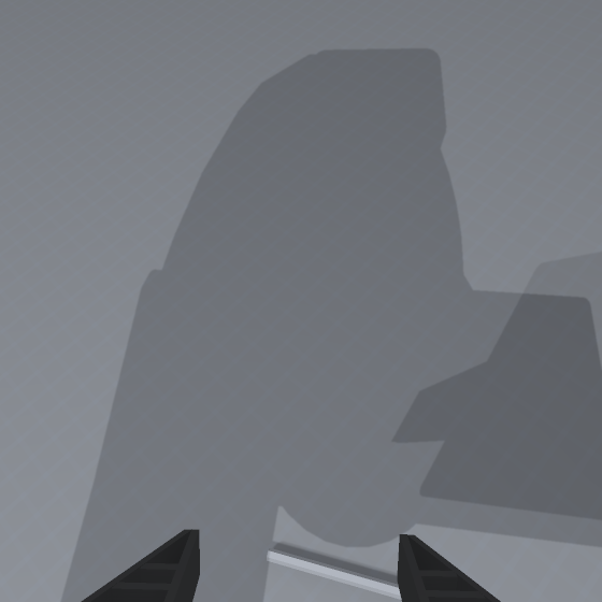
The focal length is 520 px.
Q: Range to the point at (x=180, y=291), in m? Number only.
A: 0.205
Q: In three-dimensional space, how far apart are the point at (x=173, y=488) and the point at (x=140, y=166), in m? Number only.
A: 0.149
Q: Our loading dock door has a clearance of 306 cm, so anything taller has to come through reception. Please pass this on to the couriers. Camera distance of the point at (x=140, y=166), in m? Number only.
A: 0.244
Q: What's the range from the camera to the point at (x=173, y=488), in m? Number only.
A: 0.167
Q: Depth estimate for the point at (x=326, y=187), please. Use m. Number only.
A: 0.225
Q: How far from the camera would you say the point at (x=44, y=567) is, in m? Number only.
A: 0.159
